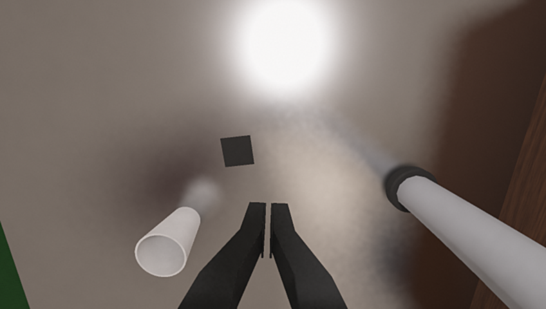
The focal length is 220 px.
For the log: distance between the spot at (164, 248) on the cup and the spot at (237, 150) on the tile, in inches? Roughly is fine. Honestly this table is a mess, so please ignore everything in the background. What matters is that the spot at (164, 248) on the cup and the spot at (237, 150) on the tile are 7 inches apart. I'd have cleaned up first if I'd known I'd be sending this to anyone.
7 inches
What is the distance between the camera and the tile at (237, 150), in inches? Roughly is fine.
13 inches
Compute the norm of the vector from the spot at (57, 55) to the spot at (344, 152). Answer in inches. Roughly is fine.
17 inches
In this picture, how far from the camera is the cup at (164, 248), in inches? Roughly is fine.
13 inches
